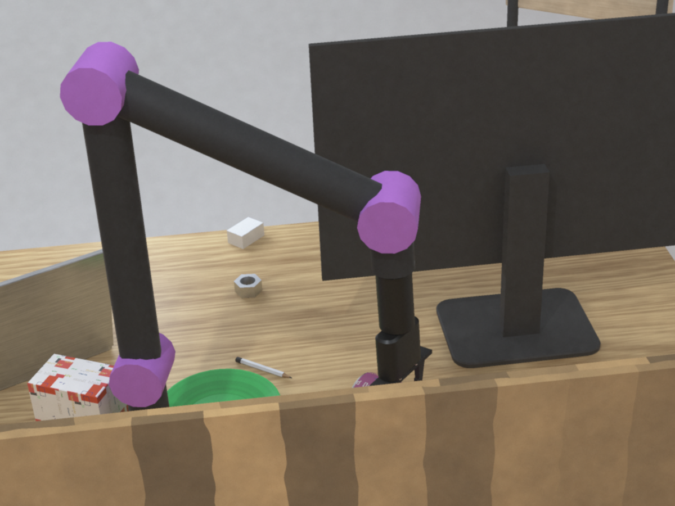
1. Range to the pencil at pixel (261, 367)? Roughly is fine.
1.7 m
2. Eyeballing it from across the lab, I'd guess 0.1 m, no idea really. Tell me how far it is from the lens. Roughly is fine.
1.7 m
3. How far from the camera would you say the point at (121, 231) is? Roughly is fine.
1.3 m
